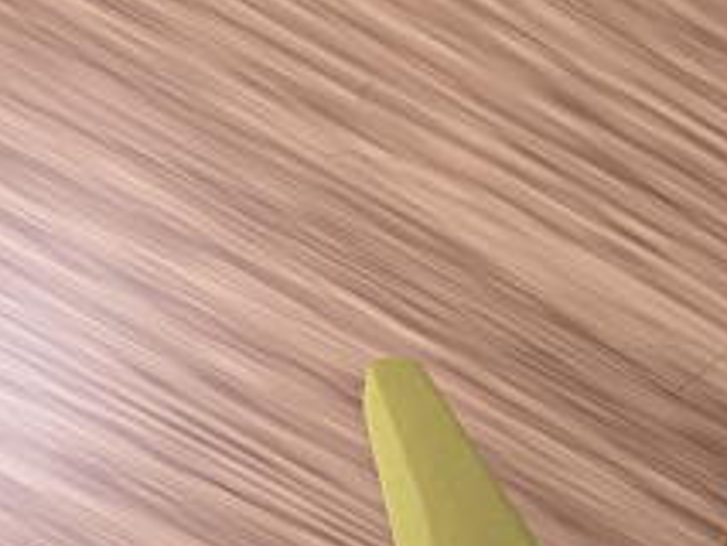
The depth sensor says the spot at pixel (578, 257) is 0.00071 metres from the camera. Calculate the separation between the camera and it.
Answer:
Roughly 0.223 metres. The 0.00071 metres figure must have the wrong number or unit.
